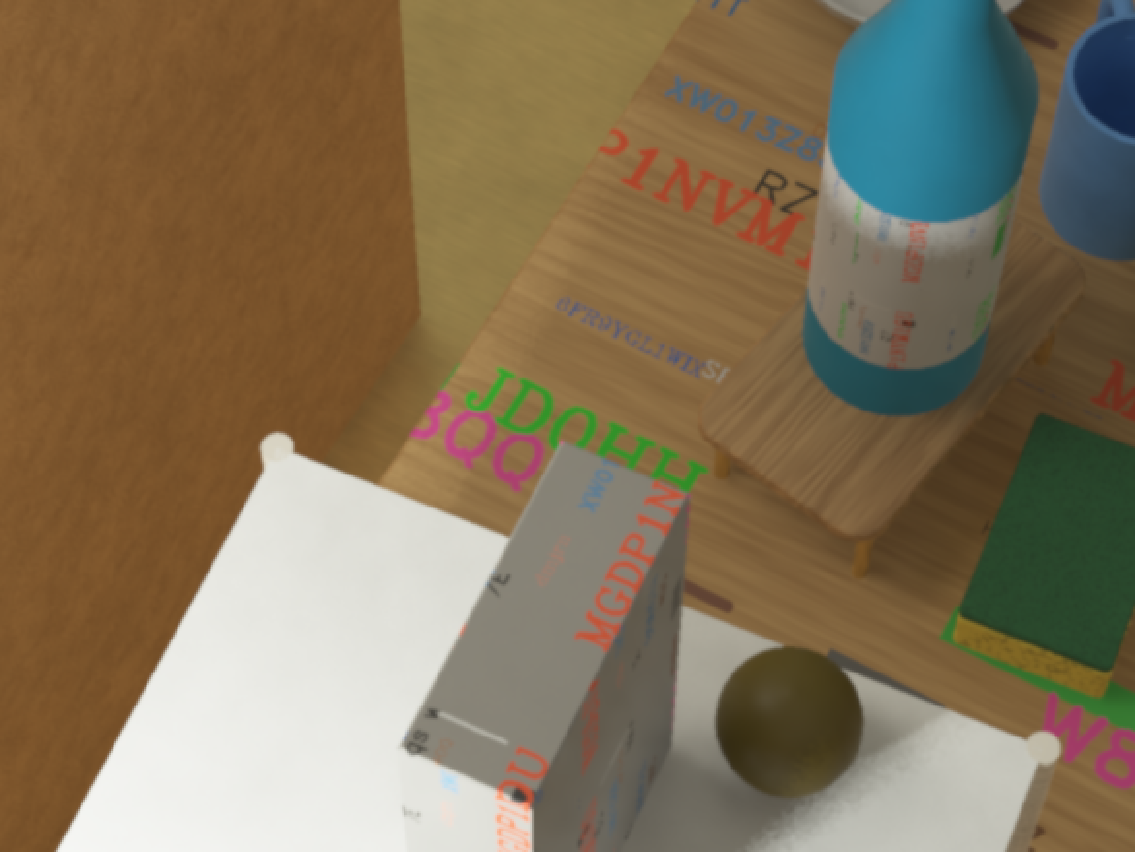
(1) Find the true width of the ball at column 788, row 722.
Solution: 4.4 centimetres
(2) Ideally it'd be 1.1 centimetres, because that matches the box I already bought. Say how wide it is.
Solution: 4.4 centimetres
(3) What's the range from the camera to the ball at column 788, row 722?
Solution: 97.4 centimetres
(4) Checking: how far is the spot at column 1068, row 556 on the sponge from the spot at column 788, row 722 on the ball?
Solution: 39.2 centimetres
